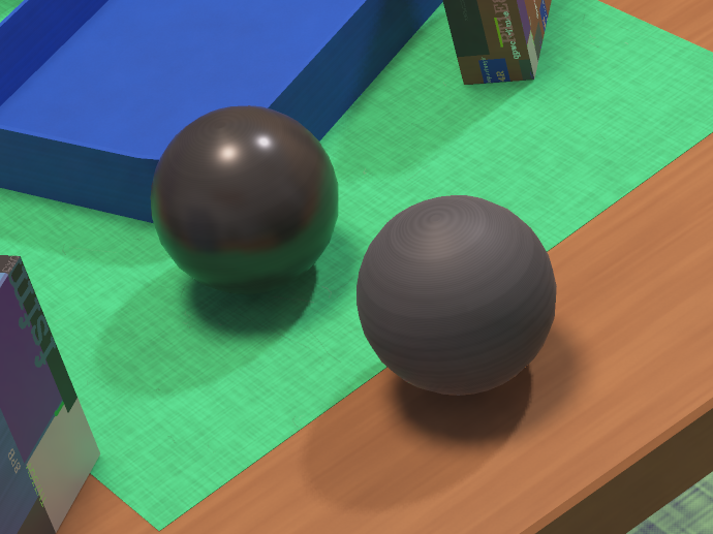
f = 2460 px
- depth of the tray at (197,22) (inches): 41
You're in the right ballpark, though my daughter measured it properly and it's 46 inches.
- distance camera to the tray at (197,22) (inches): 46
